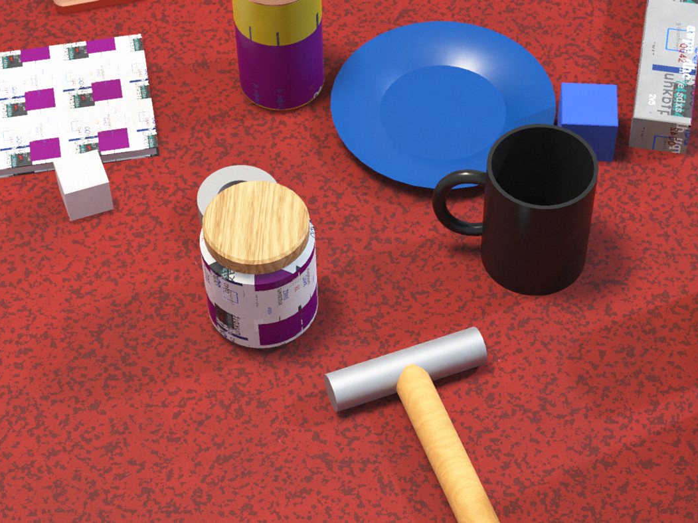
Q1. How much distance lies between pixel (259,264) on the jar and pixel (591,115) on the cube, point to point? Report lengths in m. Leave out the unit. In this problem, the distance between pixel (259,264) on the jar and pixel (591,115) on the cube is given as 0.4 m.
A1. 0.4

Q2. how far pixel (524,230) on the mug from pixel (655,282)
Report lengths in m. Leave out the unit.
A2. 0.16

